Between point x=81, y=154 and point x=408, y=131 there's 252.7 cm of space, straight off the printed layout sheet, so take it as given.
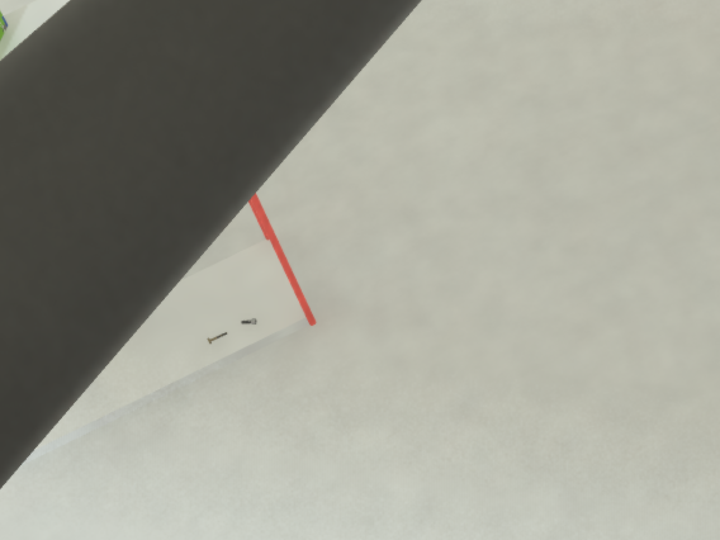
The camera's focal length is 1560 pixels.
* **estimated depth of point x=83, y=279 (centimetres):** 40.8
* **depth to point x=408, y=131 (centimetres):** 293
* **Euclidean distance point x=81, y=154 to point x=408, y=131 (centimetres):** 252.7
